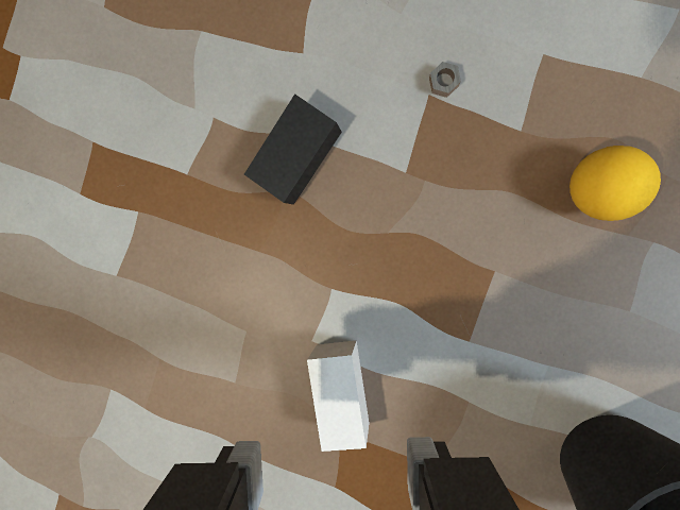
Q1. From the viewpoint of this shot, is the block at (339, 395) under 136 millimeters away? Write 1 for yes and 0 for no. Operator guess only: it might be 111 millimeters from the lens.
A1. 0

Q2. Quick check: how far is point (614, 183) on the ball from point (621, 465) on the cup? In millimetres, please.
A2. about 137 millimeters

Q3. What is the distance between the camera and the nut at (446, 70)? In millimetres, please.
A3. about 230 millimeters

